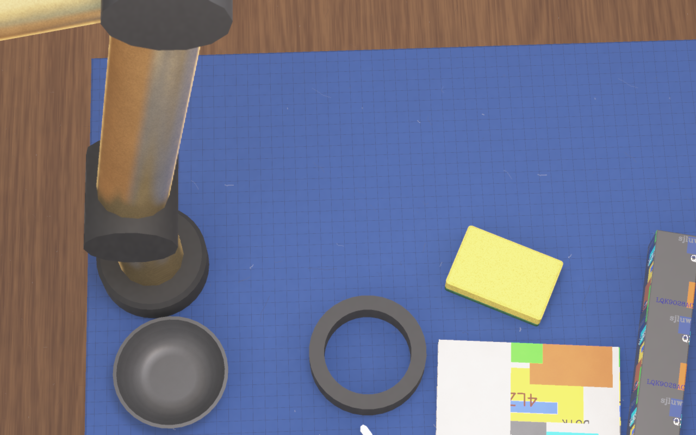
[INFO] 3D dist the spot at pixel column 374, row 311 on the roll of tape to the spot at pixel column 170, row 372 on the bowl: 19 centimetres
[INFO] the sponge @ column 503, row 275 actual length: 9 centimetres
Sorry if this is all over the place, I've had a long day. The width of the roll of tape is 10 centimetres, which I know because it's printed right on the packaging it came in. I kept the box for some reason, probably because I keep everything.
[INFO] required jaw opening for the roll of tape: 10 centimetres
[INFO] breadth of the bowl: 10 centimetres
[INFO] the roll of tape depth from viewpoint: 143 centimetres
